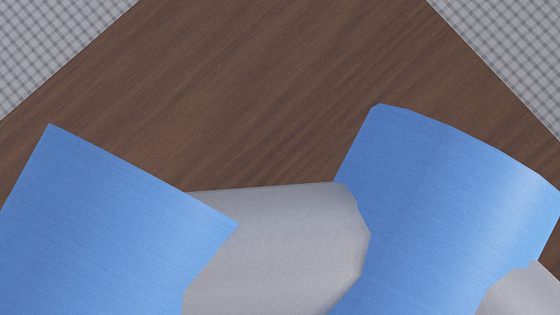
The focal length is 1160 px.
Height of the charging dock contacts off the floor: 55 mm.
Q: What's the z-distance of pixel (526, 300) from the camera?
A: 517 mm.
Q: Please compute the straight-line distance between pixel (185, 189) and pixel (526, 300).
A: 459 mm.
